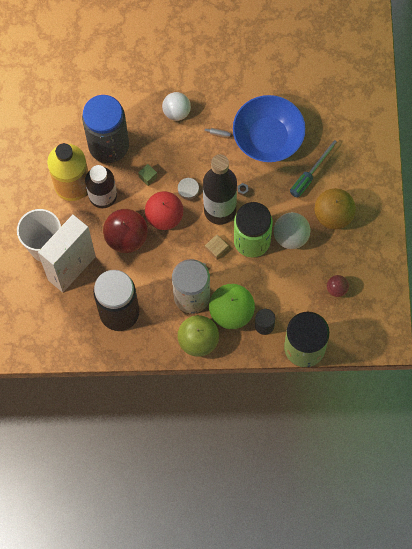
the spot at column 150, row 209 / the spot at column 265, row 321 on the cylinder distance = 0.29m.
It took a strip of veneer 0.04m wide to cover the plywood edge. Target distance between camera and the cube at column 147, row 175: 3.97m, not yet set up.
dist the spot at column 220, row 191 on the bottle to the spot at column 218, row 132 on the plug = 0.22m.
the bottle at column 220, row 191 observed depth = 2.59m.
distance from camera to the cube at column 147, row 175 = 2.74m.
